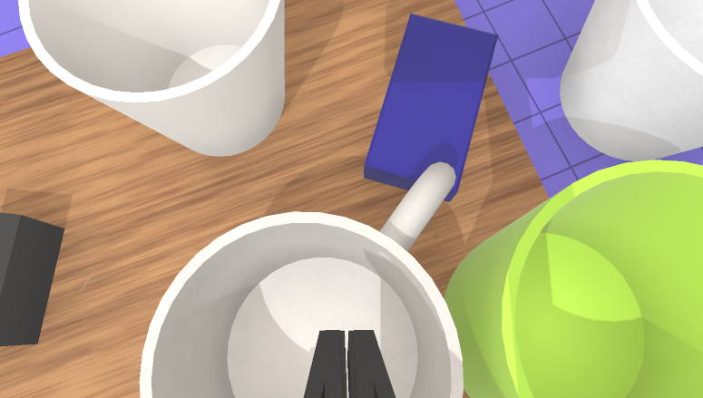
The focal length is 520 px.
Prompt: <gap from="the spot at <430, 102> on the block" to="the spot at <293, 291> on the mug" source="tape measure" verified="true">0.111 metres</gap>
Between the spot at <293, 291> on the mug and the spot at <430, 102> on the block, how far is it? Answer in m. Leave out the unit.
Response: 0.111

